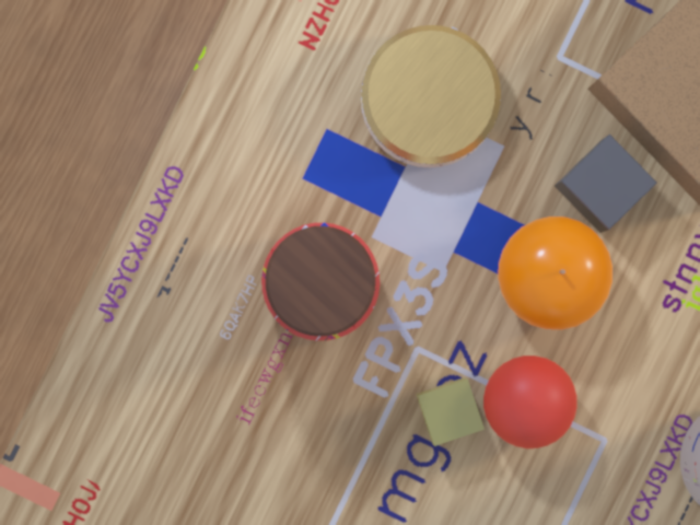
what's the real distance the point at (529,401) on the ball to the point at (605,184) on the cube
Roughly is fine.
Roughly 14 centimeters in a straight line.
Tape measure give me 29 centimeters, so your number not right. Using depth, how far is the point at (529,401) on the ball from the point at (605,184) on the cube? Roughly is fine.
You said it's 29 centimeters.
